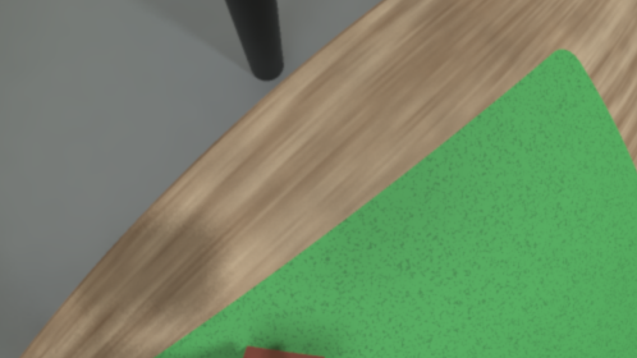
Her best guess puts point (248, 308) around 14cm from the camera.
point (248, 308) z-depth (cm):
17
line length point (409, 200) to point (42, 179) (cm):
115
